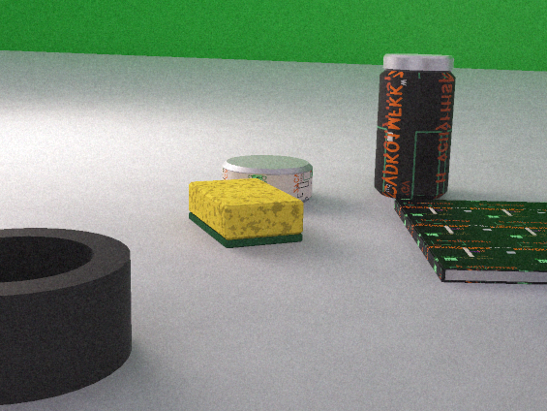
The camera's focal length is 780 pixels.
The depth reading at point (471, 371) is 0.372 m.
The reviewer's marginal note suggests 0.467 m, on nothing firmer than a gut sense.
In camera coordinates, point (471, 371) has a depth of 0.372 m.
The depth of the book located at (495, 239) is 0.573 m.
